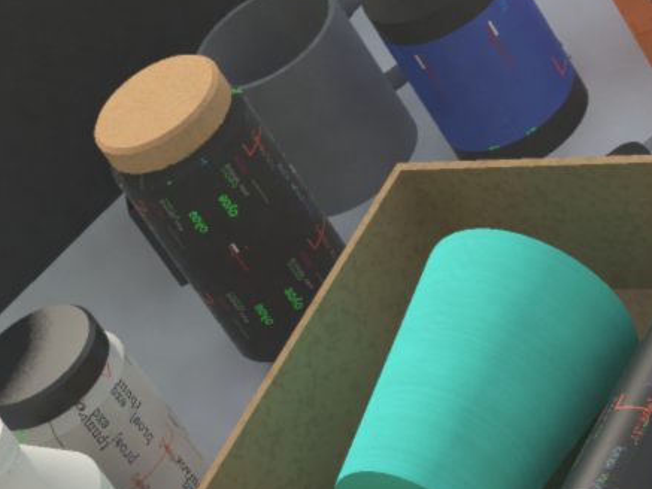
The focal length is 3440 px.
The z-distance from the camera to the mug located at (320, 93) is 5 feet.
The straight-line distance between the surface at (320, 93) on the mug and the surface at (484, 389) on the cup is 1 foot.
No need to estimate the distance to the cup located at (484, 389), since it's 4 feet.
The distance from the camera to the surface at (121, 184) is 4 feet.
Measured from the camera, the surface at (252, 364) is 5 feet away.
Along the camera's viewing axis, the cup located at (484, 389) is 4 feet out.
